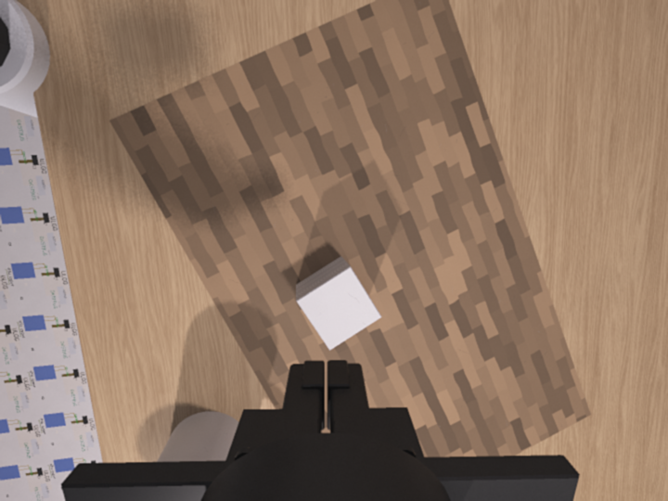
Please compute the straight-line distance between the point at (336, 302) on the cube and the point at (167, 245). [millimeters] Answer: 178
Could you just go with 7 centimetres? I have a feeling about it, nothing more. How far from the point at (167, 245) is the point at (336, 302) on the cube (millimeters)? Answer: 178
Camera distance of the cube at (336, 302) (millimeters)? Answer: 284
